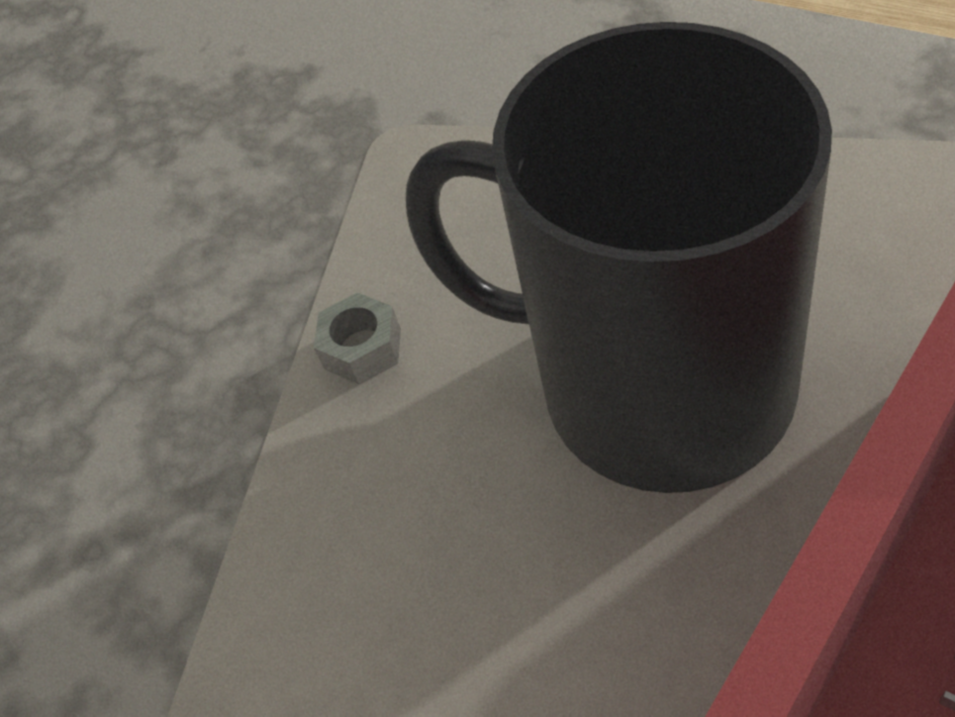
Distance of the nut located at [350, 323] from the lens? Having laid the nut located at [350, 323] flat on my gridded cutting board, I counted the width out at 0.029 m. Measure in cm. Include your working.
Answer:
Real size ≈ 2.9 cm, as given
Endpoints: (318, 358), (396, 318)
Size in the image = √((396 − 318)² + (358 − 318)²) = 88 px
Focal length ≈ 1070 px
Distance from the camera = focal length × real size ÷ size in the image = 1070 × 2.9 ÷ 88 = 35.3 cm
